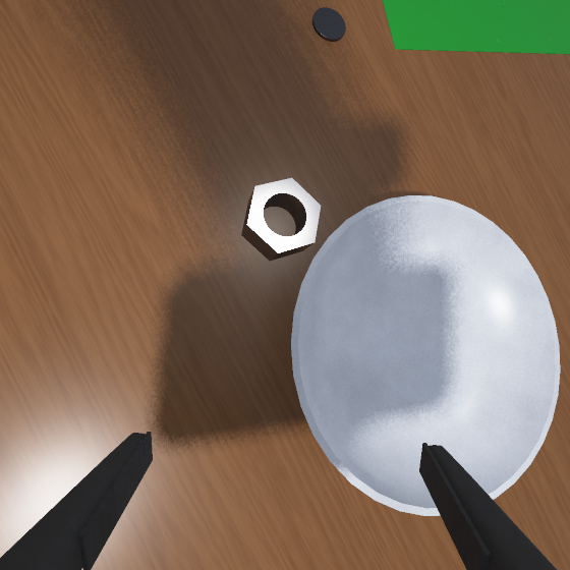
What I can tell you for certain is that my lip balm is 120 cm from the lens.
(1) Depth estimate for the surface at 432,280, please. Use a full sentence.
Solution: Measured from the camera, the surface at 432,280 is 18.9 cm away.
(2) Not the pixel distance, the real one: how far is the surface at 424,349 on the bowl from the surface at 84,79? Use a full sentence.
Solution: Going straight from the surface at 424,349 on the bowl to the surface at 84,79 covers 21 cm.
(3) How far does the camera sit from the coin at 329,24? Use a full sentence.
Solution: Along the camera's viewing axis, the coin at 329,24 is 19.8 cm out.
